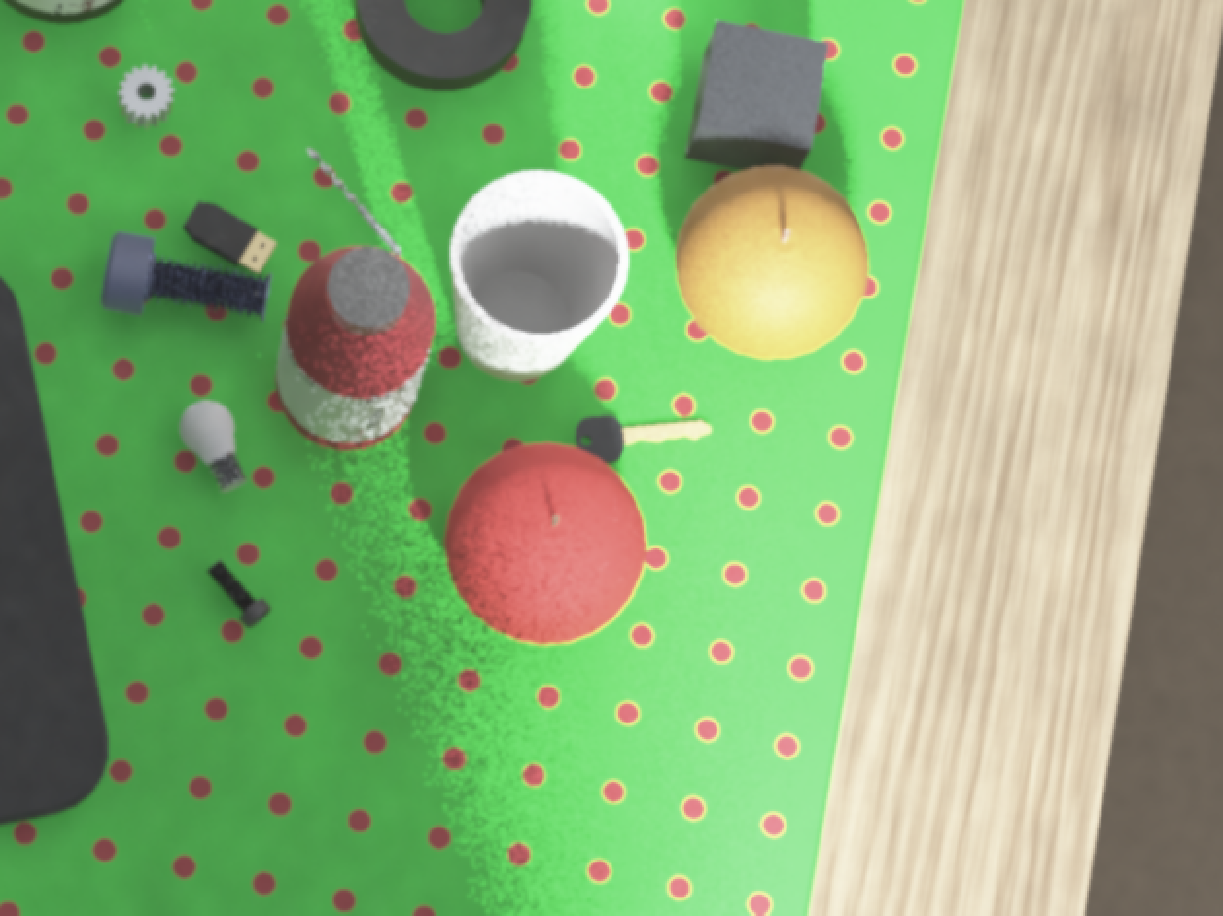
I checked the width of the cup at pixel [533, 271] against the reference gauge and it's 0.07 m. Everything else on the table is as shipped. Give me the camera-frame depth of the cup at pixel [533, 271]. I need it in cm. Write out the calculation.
True span ≈ 7.0 cm (given)
Edge pixels: (459, 337), (599, 197)
Span in the image = √((599 - 459)² + (337 - 197)²) = 198 px
Focal length ≈ 5350 px
Depth = focal length · true span / span in the image = 5350 · 7.0 / 198 = 189.1 cm
